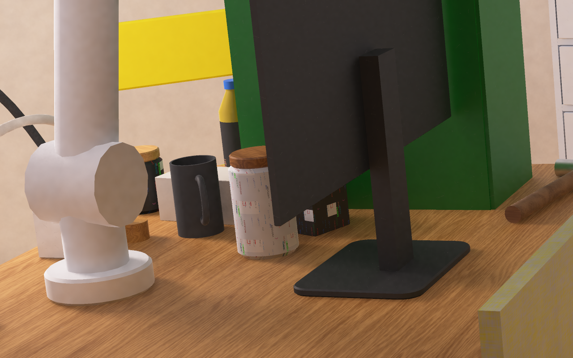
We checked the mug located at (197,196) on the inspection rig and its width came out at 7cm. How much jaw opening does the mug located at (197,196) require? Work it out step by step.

Physical size = 7.0 cm (given)
Answer: 7.0 cm
